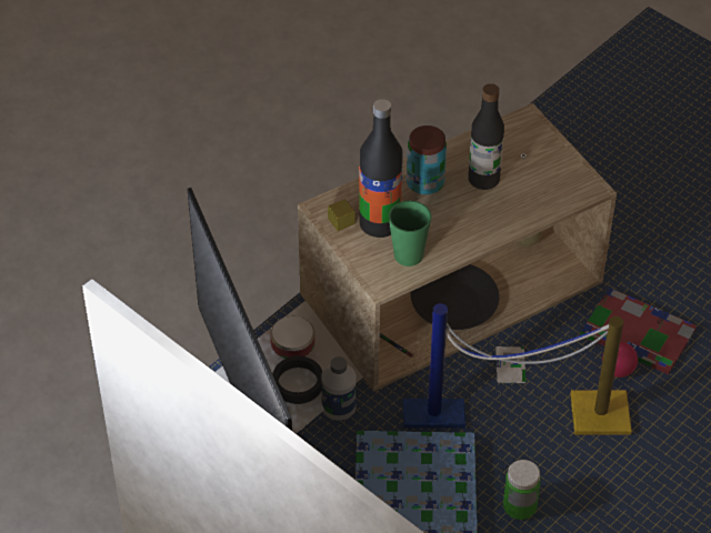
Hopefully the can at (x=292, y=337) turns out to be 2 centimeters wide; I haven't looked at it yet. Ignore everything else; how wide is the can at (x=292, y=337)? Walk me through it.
Distance from the camera ≈ 357.6 cm
Opposite edges: (271, 339), (314, 334)
Size in the image = √((314 - 271)² + (339 - 334)²) = 43 px
Focal length ≈ 1880 px
Real size = distance from the camera · size in the image / focal length = 357.6 · 43 / 1880 = 8.2 cm
